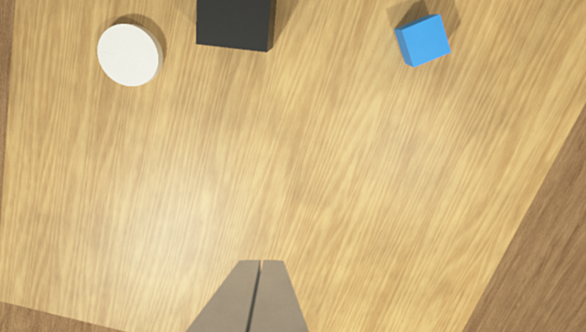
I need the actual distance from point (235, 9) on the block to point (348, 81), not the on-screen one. 0.125 m
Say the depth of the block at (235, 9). 0.307 m
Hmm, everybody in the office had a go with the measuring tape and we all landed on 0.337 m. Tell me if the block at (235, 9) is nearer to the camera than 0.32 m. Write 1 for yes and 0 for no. 0
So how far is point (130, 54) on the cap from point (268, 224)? 0.231 m
